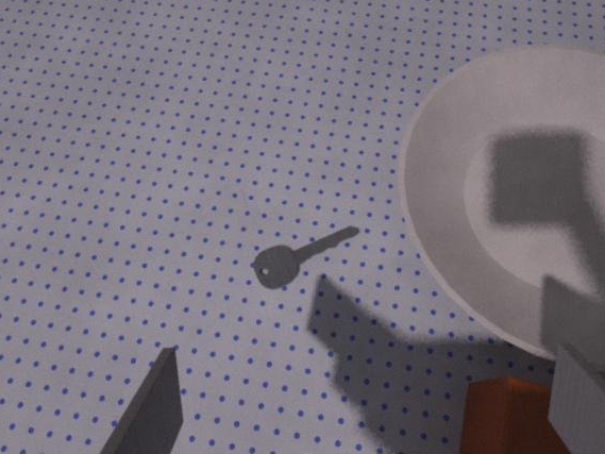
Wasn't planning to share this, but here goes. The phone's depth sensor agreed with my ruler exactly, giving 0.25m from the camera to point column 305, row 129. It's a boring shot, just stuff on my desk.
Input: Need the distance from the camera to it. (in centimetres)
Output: 25 centimetres
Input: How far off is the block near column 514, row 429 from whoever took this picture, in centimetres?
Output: Approx. 14.5 centimetres
